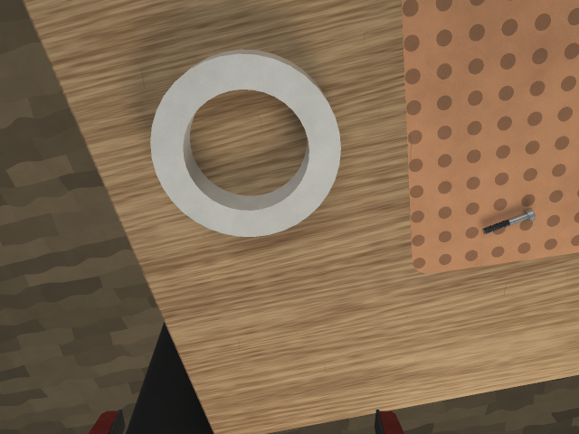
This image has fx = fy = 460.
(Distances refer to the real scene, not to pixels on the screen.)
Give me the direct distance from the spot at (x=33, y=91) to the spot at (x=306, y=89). Approx. 1107 mm.
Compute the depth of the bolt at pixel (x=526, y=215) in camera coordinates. Approx. 320 mm.
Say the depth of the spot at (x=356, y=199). Approx. 319 mm.
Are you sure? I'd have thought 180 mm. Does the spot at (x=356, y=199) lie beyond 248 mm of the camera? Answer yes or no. Yes.
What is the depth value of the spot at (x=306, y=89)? Approx. 262 mm.
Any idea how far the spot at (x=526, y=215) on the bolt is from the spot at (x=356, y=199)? Approx. 119 mm.
